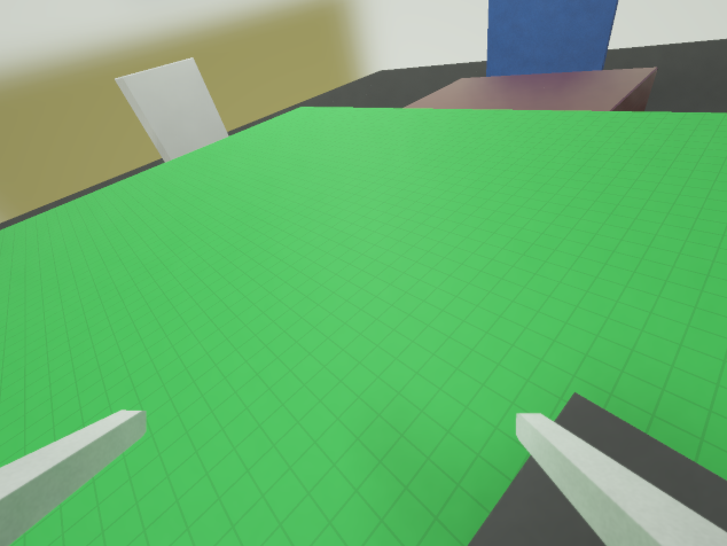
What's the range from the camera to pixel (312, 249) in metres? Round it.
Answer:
0.38 meters
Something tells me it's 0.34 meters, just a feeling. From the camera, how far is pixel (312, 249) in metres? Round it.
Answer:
0.38 meters
